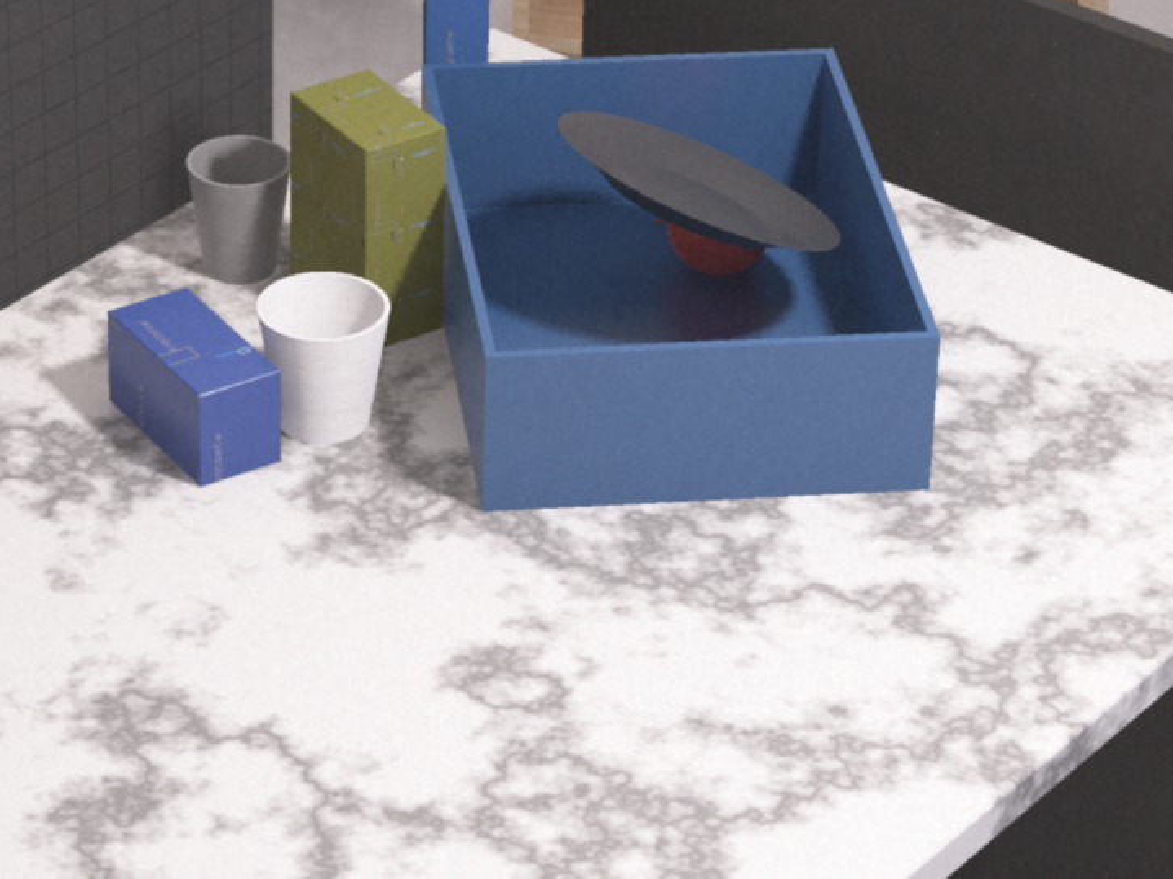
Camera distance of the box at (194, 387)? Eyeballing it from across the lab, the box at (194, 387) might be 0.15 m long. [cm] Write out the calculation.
True span ~ 15.2 cm
Endpoints: (115, 309), (275, 462)
Span in the image = sqrt((275 - 115)**2 + (462 - 309)**2) = 221 px
Focal length ~ 4940 px
Distance from the camera = focal length * true span / span in the image = 4940 * 15.2 / 221 = 339.8 cm
